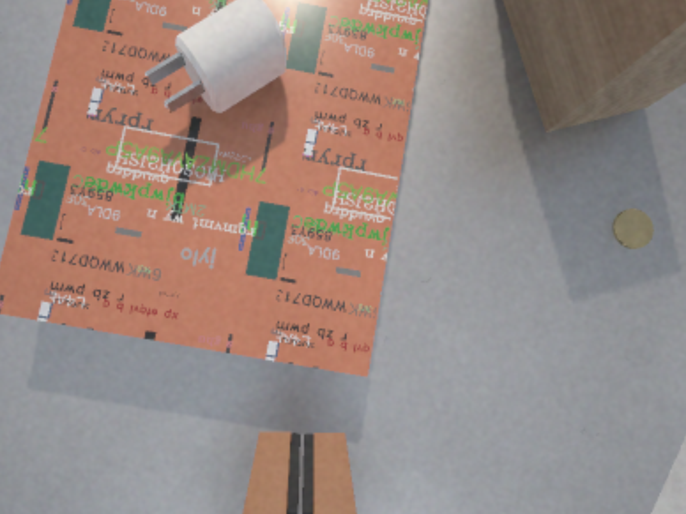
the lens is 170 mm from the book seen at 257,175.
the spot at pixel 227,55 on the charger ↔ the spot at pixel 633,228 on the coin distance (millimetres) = 189
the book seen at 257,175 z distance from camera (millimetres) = 170
